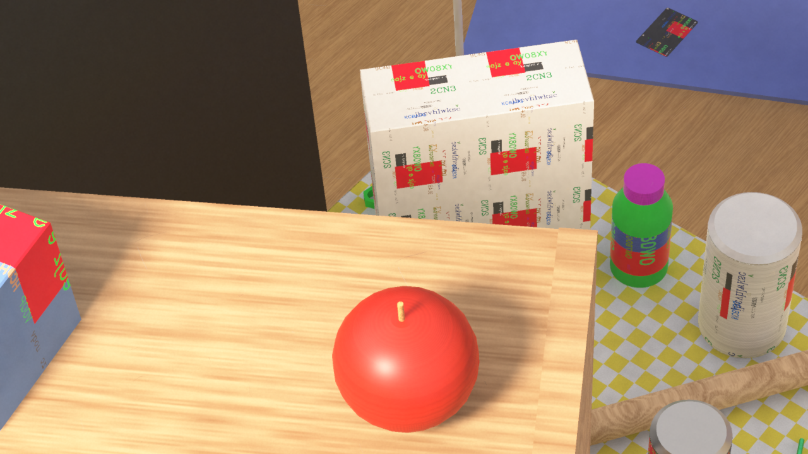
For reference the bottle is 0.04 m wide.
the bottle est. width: 0.04 m
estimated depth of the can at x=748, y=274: 1.21 m
